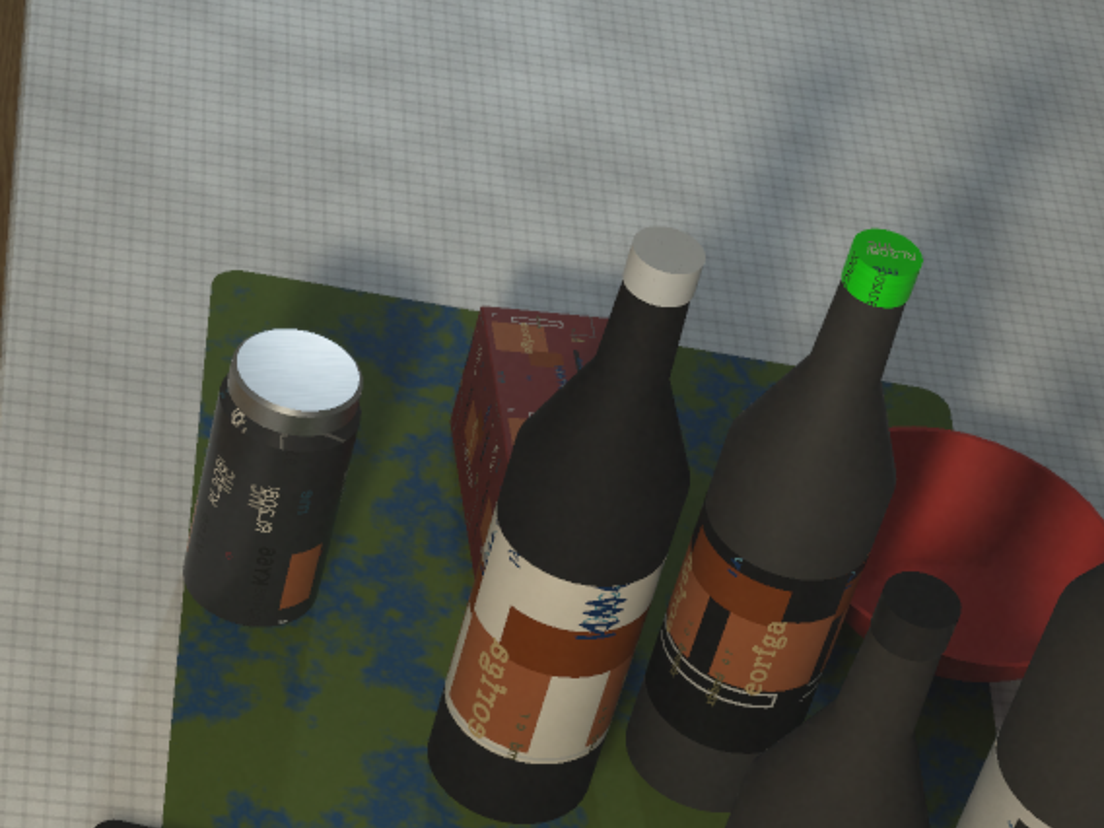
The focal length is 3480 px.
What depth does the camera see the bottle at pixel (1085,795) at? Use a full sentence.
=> The depth of the bottle at pixel (1085,795) is 141 cm.
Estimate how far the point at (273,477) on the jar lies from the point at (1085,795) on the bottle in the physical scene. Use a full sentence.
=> The vector from the point at (1085,795) on the bottle to the point at (273,477) on the jar has a length of 39 cm.
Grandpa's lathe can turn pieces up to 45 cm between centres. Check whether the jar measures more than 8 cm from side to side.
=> nope
